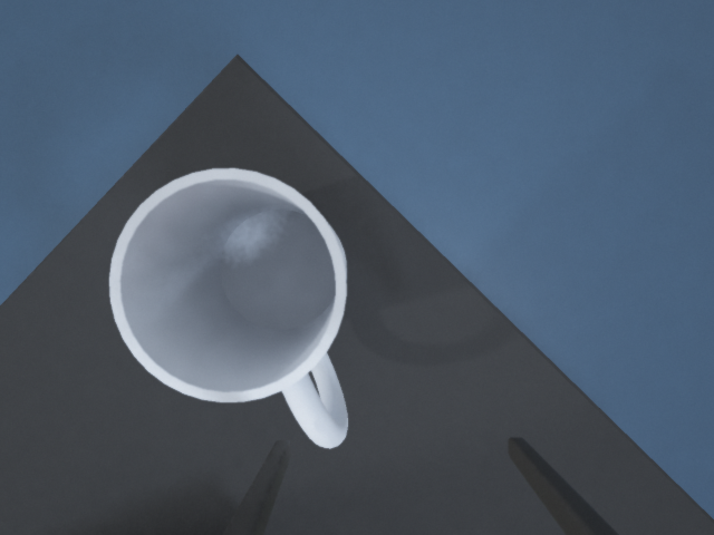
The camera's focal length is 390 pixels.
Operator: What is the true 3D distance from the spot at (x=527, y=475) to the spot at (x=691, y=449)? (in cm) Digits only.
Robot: 136.4
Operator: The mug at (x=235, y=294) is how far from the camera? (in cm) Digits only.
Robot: 19.7
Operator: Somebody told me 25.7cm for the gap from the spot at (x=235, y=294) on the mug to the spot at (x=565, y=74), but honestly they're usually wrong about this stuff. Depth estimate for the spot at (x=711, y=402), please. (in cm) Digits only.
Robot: 105.9
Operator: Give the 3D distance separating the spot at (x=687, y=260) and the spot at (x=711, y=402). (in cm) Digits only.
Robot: 39.5
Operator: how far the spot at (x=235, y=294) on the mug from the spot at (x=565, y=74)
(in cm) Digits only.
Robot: 112.6
